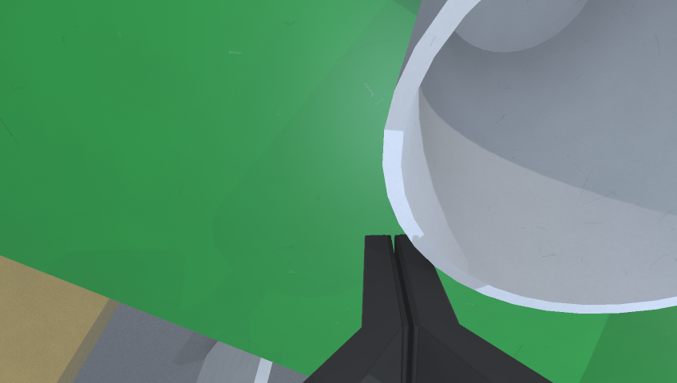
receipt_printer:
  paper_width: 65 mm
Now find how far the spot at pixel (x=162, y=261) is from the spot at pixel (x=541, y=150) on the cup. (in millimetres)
Approx. 227 mm
